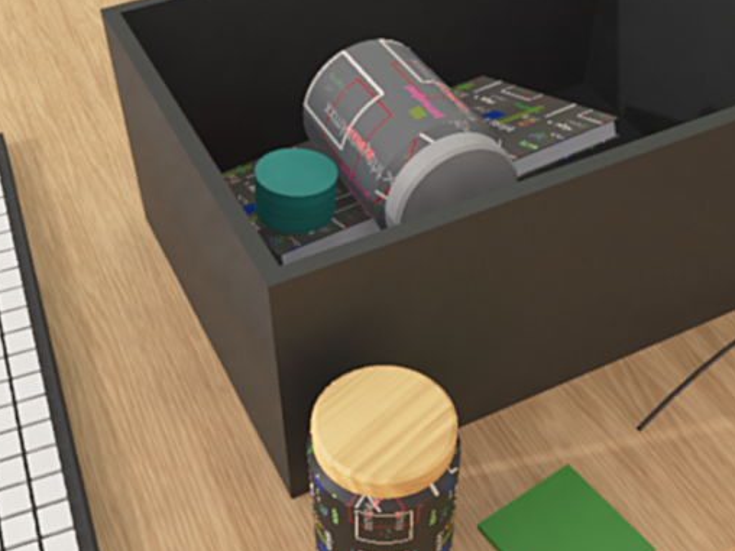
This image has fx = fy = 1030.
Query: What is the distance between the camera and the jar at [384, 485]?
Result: Approximately 44.3 centimetres.
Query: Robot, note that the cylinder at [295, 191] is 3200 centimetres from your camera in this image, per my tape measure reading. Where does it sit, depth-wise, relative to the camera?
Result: About 53.7 centimetres, going by the photo. Is 3200 centimetres a typo?
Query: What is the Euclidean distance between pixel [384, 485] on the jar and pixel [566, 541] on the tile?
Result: The distance is about 14.9 centimetres.
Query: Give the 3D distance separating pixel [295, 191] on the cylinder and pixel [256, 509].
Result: ~17.7 centimetres
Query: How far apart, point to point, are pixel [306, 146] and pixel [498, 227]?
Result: Around 22.1 centimetres.
